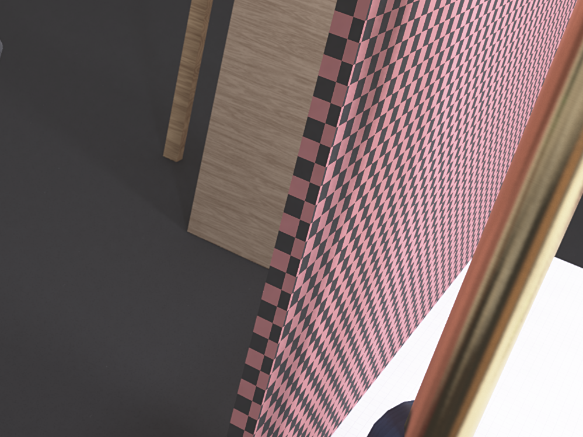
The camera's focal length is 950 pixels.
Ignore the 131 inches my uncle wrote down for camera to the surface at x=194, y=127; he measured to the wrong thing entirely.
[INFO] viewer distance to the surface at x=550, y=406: 43 inches
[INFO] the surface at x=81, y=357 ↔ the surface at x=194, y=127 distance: 56 inches
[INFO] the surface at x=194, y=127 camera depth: 130 inches
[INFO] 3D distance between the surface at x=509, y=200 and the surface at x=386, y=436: 9 inches
